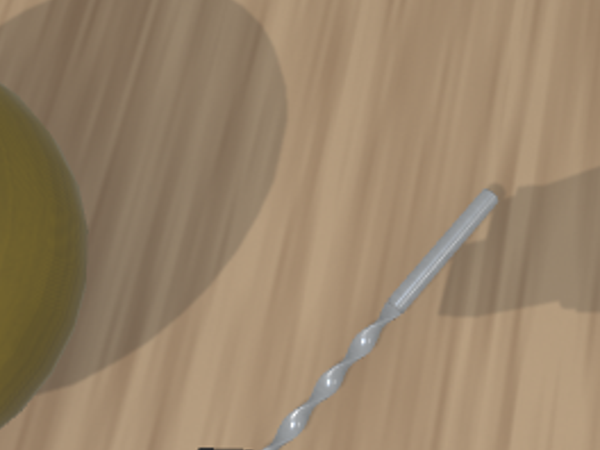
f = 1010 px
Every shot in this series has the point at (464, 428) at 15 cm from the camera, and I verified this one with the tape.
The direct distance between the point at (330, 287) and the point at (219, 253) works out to 2 cm.
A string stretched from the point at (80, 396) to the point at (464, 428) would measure 6 cm.
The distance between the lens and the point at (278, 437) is 15 cm.
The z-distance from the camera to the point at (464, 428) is 15 cm.
